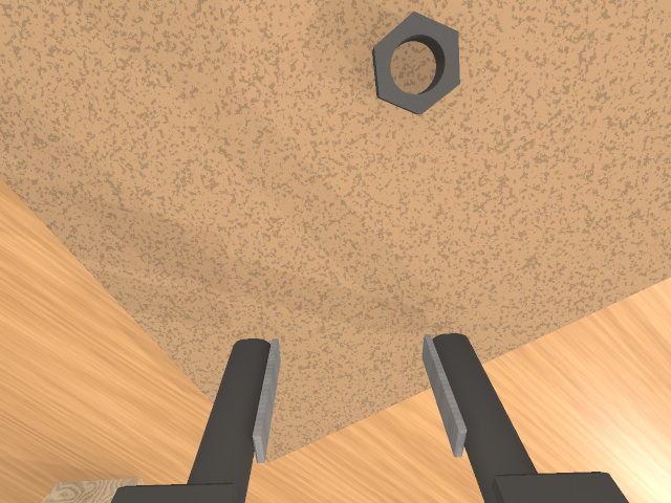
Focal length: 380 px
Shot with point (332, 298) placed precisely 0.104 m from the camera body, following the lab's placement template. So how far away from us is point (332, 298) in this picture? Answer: 0.104 m
